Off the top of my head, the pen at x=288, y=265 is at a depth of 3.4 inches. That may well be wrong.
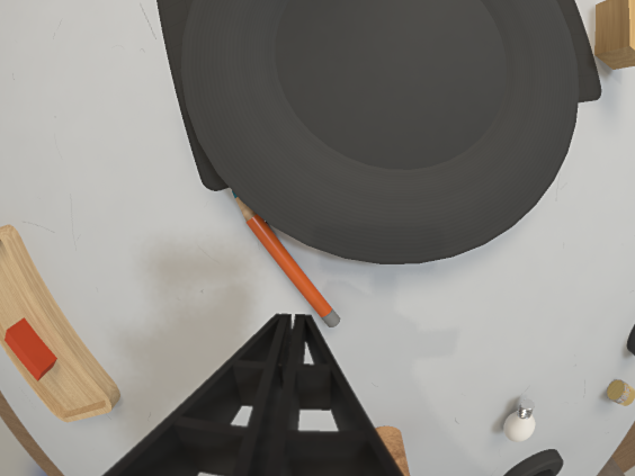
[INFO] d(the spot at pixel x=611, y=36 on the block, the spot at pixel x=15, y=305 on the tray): 22.7 inches.
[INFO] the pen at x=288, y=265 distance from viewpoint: 7 inches.
